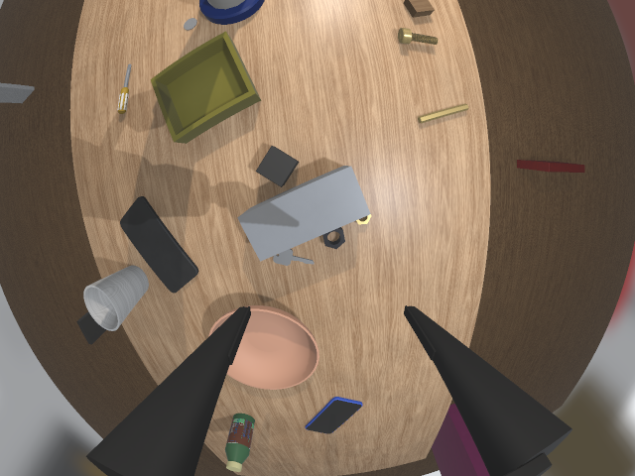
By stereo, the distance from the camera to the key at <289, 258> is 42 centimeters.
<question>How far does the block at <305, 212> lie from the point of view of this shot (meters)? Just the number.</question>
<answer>0.325</answer>
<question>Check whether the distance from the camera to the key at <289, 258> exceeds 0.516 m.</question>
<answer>Nope.</answer>
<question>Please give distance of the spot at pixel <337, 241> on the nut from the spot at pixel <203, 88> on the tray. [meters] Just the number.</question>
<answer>0.345</answer>
